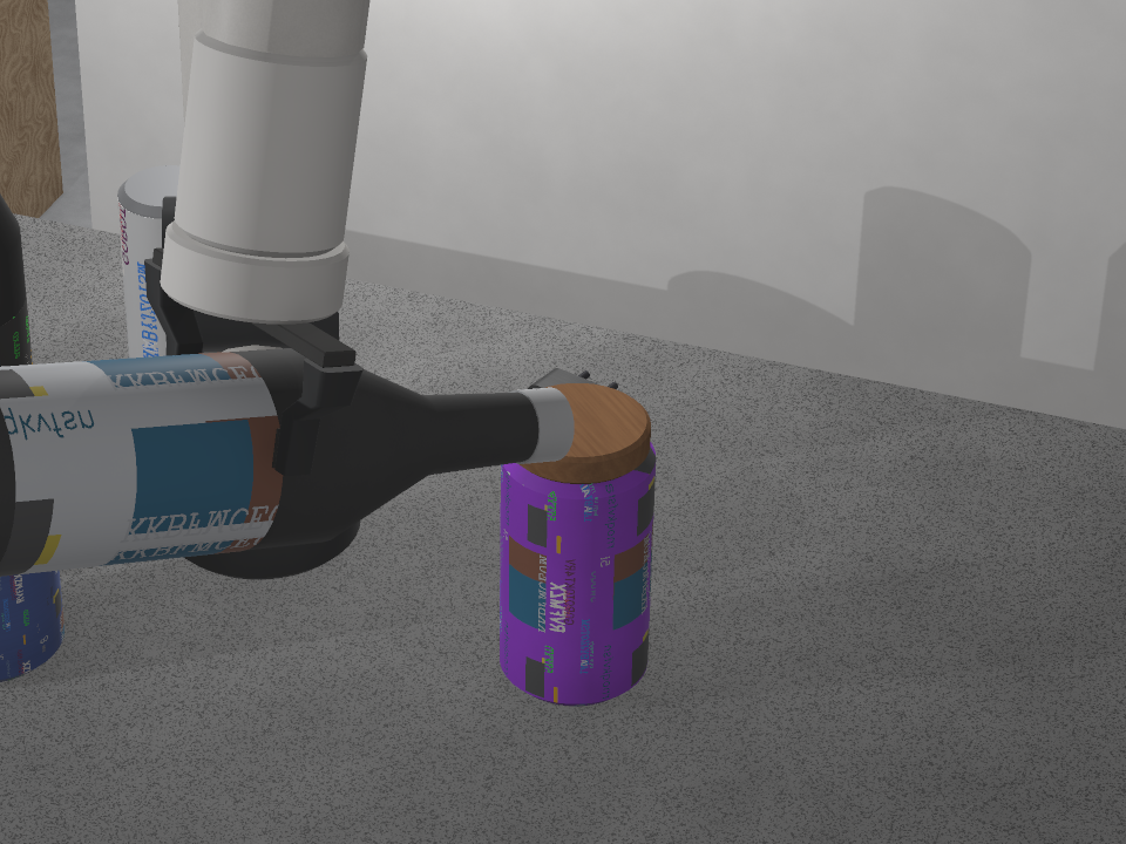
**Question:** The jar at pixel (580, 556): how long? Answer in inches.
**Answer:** 6.1

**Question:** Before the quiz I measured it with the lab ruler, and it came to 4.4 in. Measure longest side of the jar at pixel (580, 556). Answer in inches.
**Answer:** 4.4

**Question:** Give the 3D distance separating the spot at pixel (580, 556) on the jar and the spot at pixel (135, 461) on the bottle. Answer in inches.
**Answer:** 10.4

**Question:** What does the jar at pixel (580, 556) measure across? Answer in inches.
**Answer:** 2

